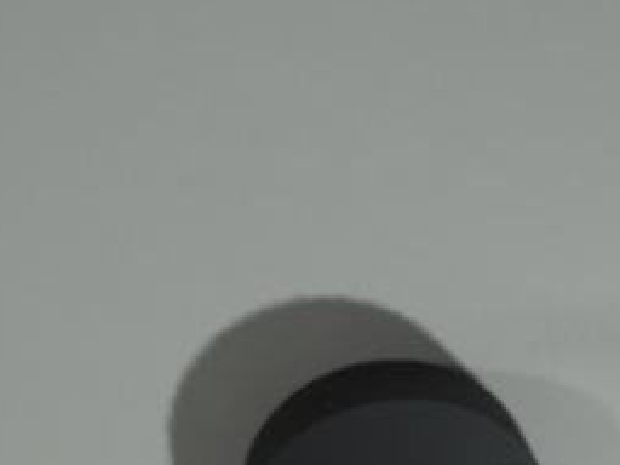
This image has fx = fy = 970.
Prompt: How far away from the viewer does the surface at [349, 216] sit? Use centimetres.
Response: 20.3 cm

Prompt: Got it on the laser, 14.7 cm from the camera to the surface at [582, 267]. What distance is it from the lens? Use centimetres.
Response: 14.7 cm

